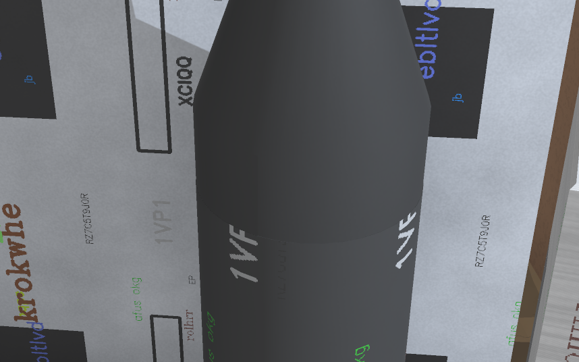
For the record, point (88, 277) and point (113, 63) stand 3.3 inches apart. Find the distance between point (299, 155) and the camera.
9.5 inches
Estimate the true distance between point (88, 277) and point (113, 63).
3.3 inches
